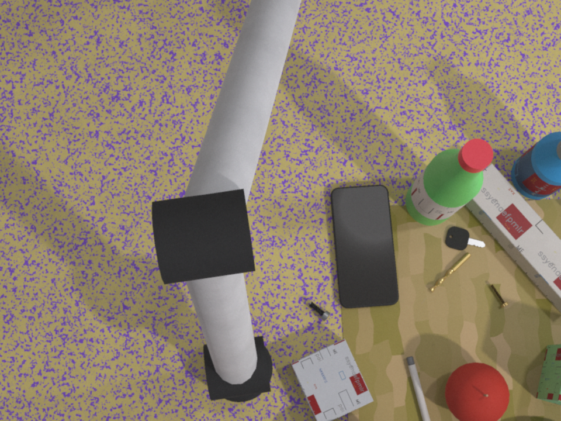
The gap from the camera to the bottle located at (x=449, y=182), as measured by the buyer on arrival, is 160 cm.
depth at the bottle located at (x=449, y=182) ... 160 cm.
